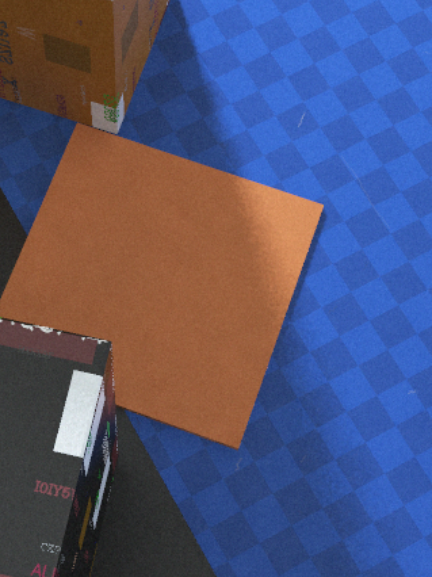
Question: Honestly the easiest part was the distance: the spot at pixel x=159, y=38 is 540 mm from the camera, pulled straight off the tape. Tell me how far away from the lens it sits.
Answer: It's 540 mm.

